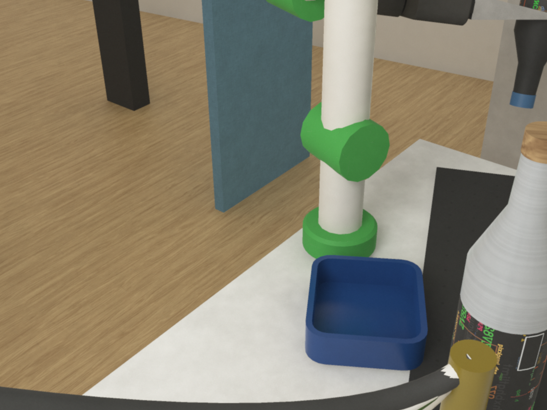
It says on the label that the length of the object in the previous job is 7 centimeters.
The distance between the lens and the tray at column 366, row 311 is 77 centimeters.
